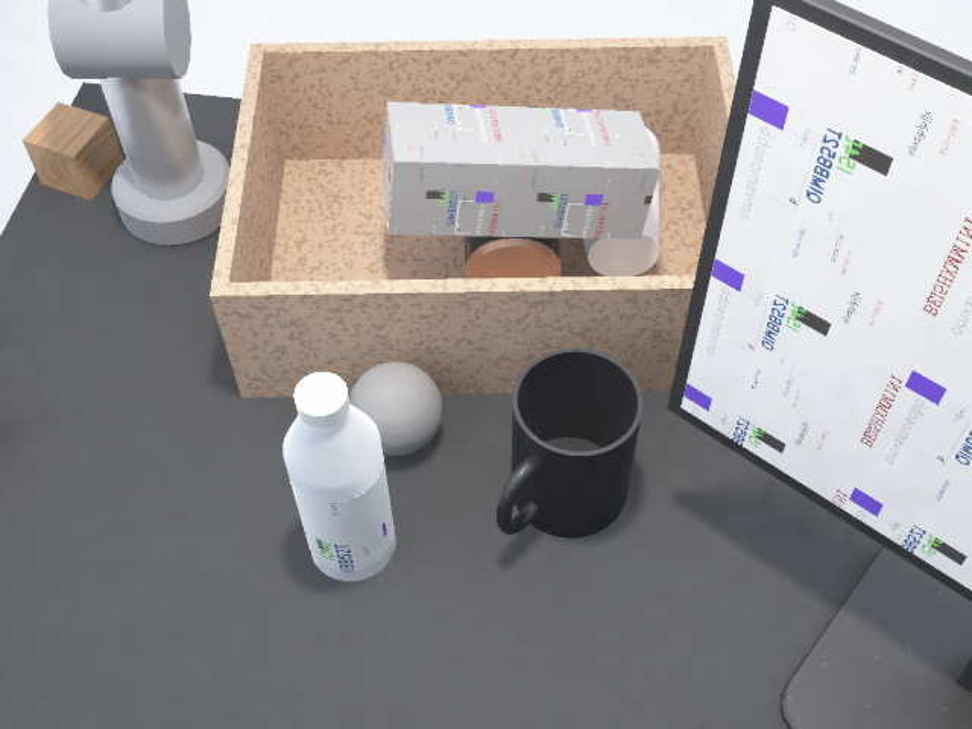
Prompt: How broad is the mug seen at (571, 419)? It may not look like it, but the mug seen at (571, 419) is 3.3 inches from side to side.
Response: 3.3 inches wide.

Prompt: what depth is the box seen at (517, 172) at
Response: 33.5 inches from the camera.

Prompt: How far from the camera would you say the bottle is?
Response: The camera is 28.8 inches from the bottle.

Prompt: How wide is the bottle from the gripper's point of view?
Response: 2.3 inches

